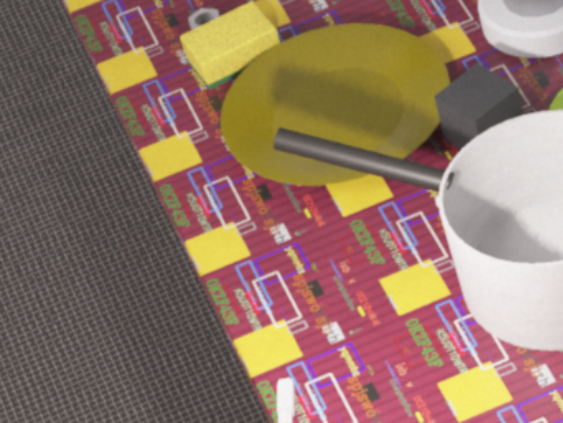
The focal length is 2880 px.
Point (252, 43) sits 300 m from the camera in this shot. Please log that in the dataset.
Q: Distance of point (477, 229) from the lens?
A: 273 centimetres
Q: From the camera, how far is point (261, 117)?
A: 293 centimetres
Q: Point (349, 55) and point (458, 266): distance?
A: 40 centimetres
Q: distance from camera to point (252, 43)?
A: About 297 centimetres, going by the photo. Is 300 m a typo?
